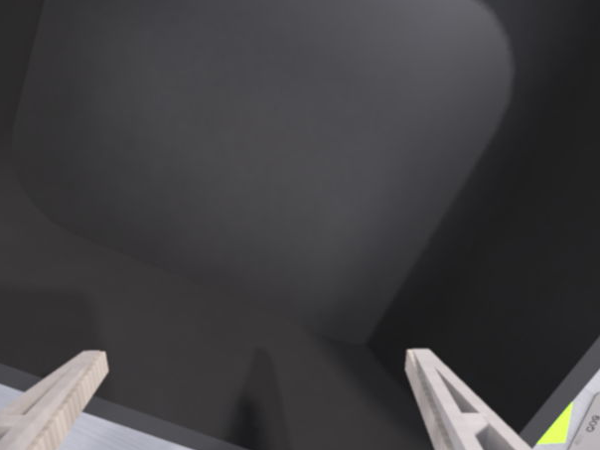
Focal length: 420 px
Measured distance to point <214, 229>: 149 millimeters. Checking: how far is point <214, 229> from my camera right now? 149 millimeters.
